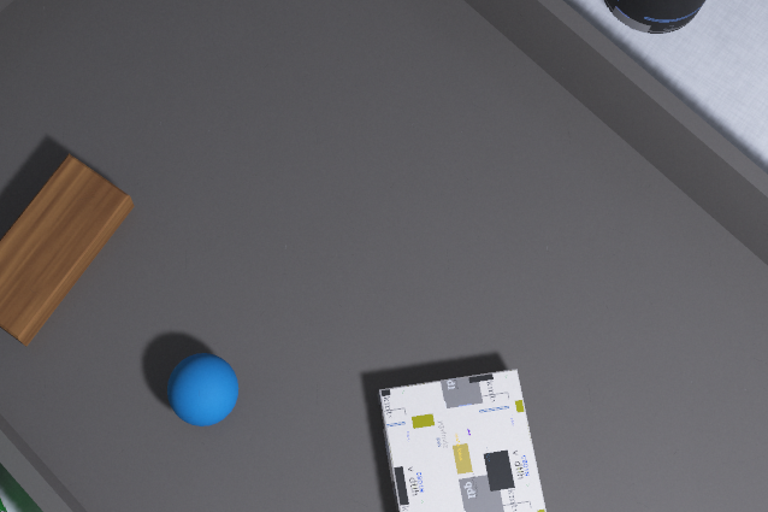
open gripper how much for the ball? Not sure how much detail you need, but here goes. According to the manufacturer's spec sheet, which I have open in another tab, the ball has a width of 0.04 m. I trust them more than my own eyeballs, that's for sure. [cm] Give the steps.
Real span ≈ 4.0 cm (from the question)
So the width is 4.0 cm.
